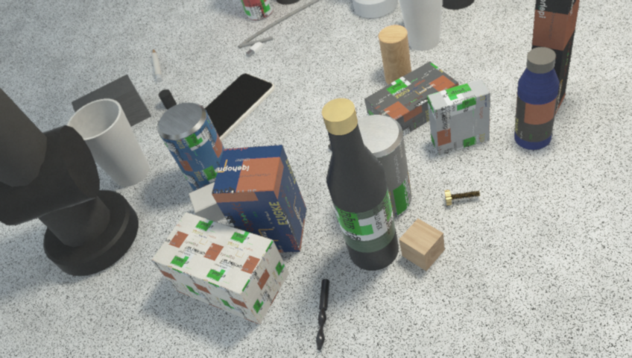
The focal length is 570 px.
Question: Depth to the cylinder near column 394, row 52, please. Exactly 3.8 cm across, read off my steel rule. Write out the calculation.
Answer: True size = 3.8 cm (given)
Edge pixels: (382, 56), (408, 52)
Size in the image = √((408 - 382)² + (56 - 52)²) = 26 px
Distance from the camera = focal length · true size / size in the image = 570 · 3.8 / 26 = 83.3 cm
